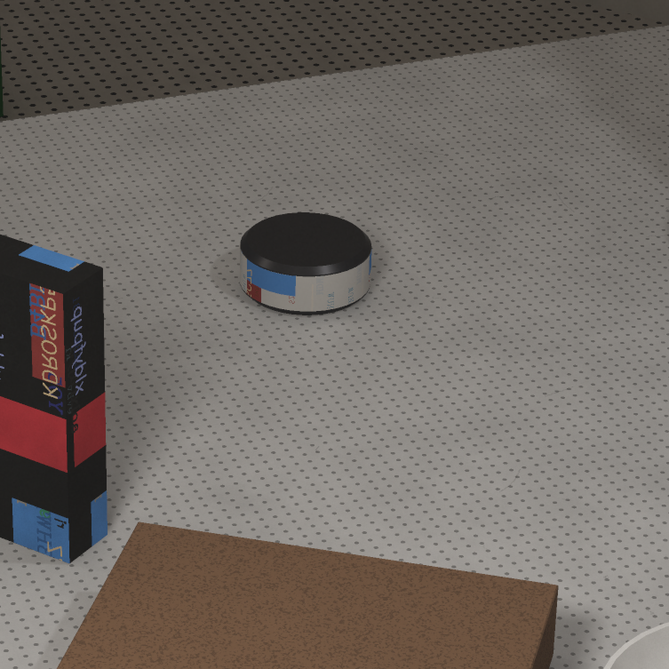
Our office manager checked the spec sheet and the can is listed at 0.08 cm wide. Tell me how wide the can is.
I think there's been a mix-up: it looks like 0.08m, not 0.08 cm.
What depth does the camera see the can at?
The camera is 1.89m from the can.
